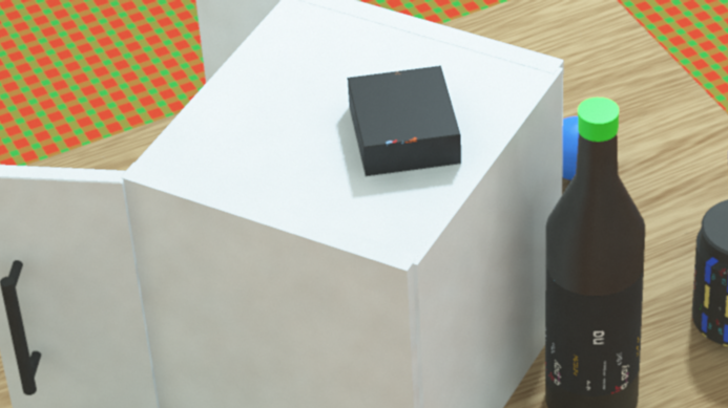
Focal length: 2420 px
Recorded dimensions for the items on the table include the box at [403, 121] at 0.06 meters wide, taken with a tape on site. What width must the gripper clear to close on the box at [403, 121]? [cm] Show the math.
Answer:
Actual size ~ 6.0 cm, as given
No estimate is needed, so the answer is 6.0 cm.
